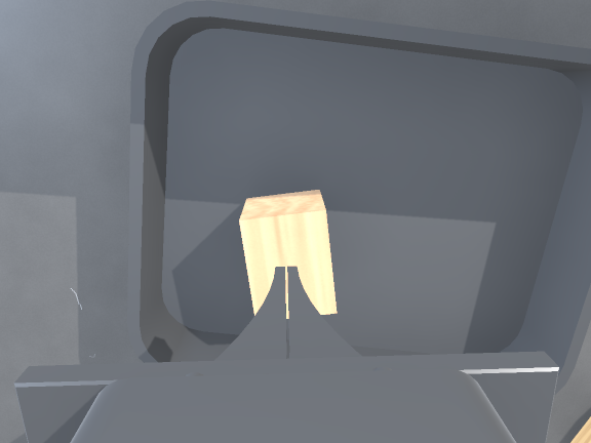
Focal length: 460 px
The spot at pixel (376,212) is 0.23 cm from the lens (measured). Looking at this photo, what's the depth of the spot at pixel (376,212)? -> 0.23 cm can't be right. It looks like about 0.225 m.
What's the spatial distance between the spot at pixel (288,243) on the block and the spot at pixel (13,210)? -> I get 0.142 m.
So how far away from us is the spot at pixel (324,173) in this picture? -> It's roughly 0.219 m from the lens.
